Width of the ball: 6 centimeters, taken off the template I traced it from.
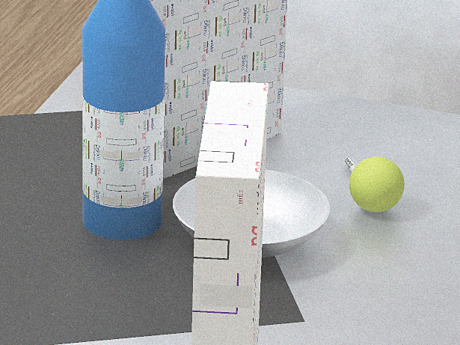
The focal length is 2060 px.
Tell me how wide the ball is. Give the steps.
Physical size ≈ 6.0 cm (as stated)
There's nothing to calculate: the width is 6.0 cm.
